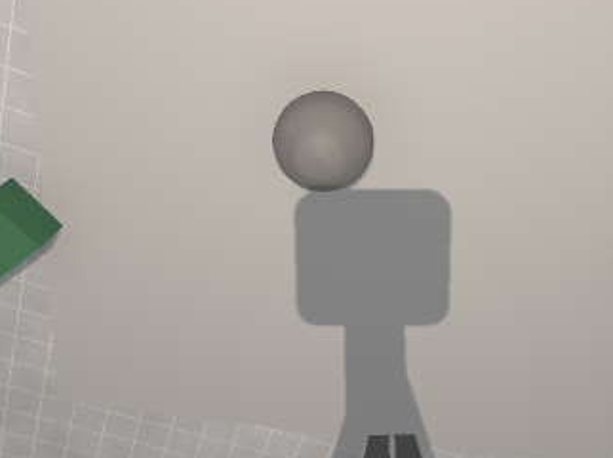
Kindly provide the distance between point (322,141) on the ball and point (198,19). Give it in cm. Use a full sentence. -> From point (322,141) on the ball to point (198,19) it is 10.3 centimeters.
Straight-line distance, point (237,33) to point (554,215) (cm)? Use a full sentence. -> The direct distance between point (237,33) and point (554,215) works out to 22.1 centimeters.
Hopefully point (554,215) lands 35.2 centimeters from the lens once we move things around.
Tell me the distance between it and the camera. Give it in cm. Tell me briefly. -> Point (554,215) is at a depth of 36.9 centimeters.
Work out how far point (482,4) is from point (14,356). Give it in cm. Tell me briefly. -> The straight-line distance between point (482,4) and point (14,356) is 40 centimeters.
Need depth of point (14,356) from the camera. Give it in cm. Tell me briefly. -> The distance from the camera to point (14,356) is 47 centimeters.
